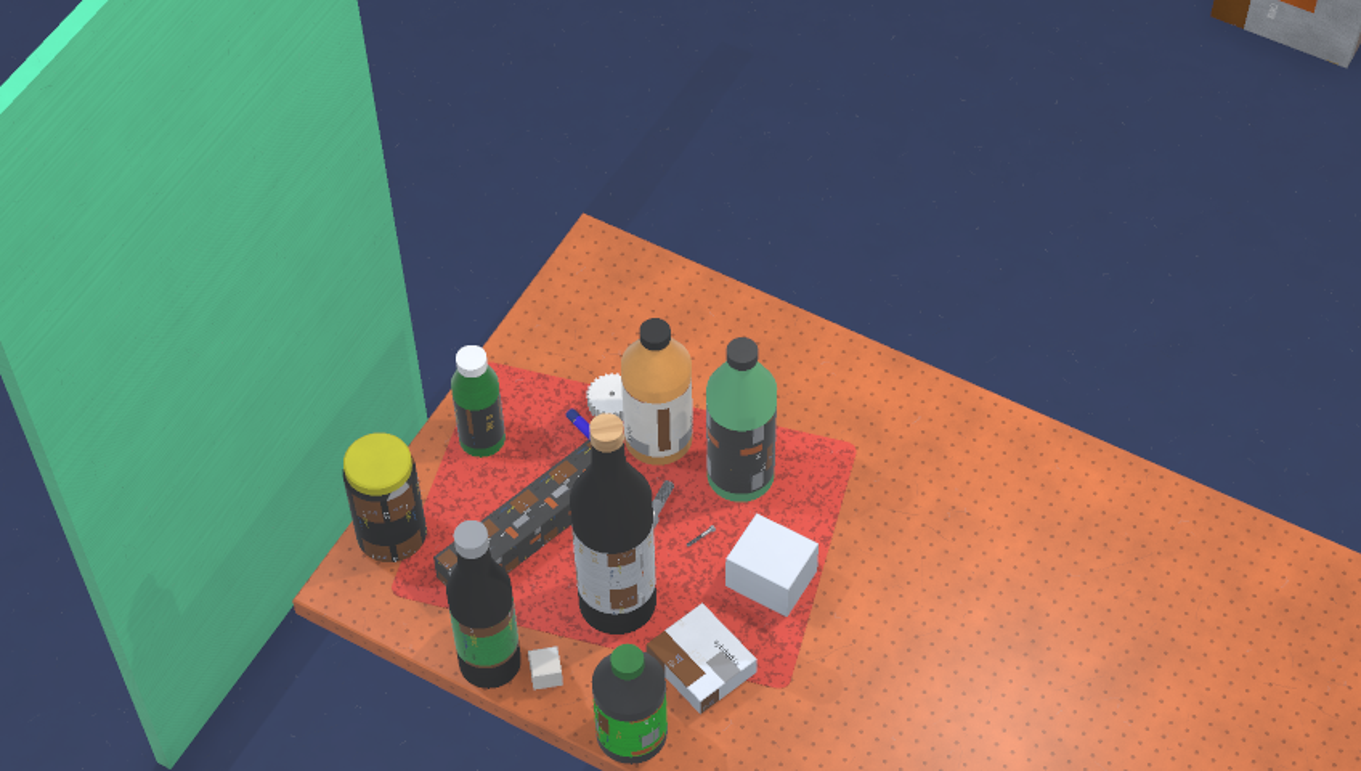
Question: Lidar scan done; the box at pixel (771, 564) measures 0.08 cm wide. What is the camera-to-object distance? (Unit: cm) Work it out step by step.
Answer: 0.08 cm can't be right, so I'll go by the picture.
Actual size ~ 7.9 cm
Endpoints: (734, 546), (807, 582)
Apparent size = sqrt((807 - 734)**2 + (582 - 546)**2) = 81 px
Focal length ~ 2510 px
Distance = focal length * actual size / apparent size = 2510 * 7.9 / 81 = 244.8 cm
